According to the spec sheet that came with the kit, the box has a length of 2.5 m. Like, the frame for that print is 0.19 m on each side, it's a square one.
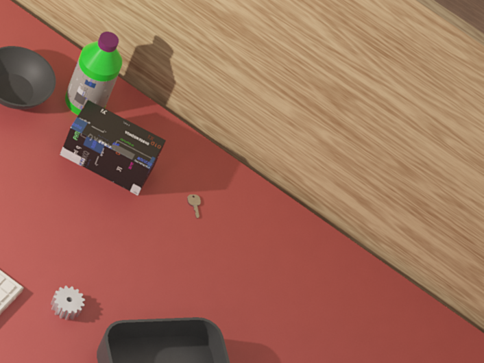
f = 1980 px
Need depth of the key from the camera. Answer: About 3.01 m from the camera.
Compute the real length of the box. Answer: I think there's been a mix-up: it looks like 0.14 m, not 2.5 m.
